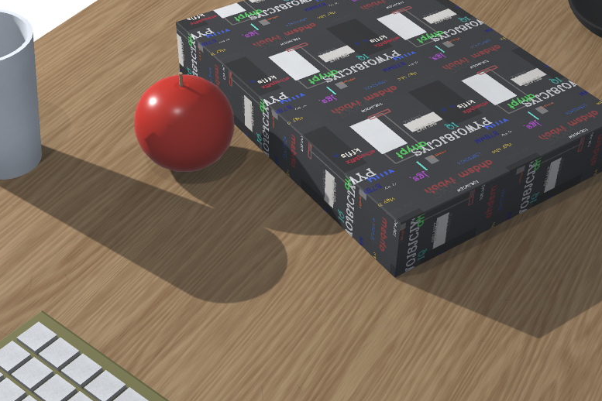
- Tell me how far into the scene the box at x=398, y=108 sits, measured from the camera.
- About 70.1 cm.
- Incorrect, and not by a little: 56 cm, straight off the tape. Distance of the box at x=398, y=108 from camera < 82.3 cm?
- Yes.
